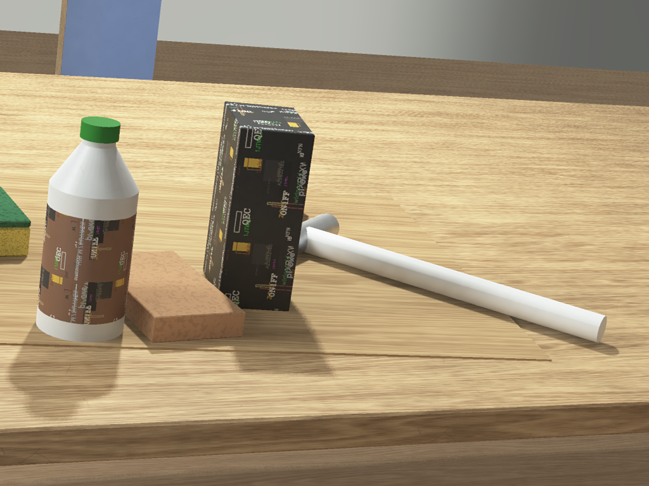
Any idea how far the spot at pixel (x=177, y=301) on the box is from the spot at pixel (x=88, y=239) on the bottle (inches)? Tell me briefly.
About 4.3 inches apart.
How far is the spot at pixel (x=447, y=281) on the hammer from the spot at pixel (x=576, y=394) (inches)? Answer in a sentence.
That's roughly 8.1 inches.
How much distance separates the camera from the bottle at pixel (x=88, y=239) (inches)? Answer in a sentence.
It's 45.4 inches away.
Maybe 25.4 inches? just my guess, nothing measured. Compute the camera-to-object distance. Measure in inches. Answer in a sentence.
The bottle at pixel (x=88, y=239) sits about 45.4 inches away.
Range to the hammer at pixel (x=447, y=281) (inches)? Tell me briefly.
54.8 inches from the camera.
